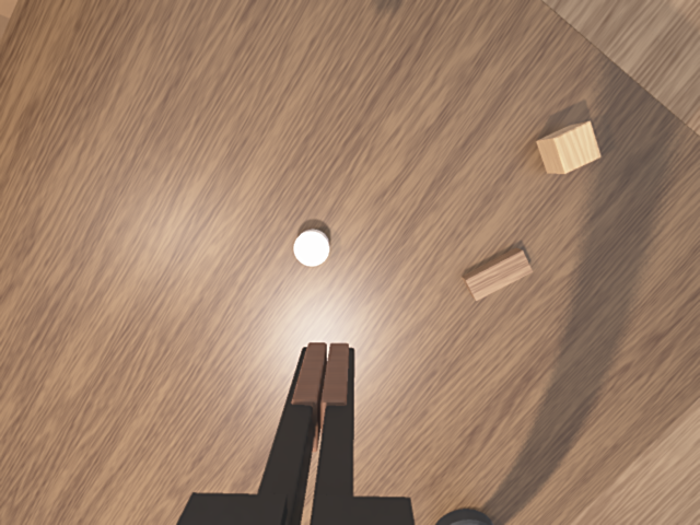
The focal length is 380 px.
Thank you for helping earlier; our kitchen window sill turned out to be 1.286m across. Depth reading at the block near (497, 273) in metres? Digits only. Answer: 0.427
